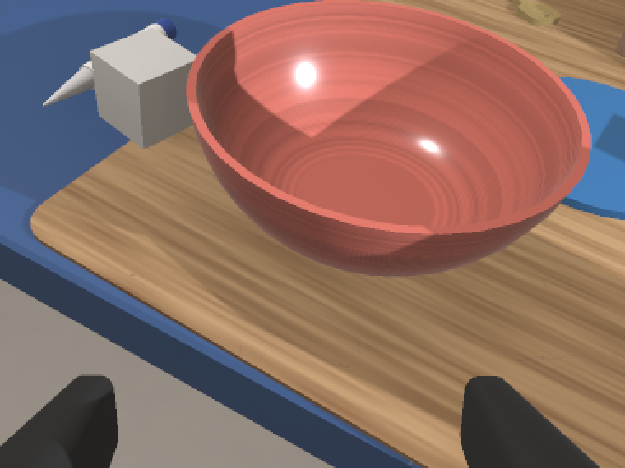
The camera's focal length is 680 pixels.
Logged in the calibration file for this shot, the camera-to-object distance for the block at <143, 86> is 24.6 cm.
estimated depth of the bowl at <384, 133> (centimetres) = 27.6
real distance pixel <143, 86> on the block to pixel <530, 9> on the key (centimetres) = 23.9
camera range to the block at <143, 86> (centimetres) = 24.6
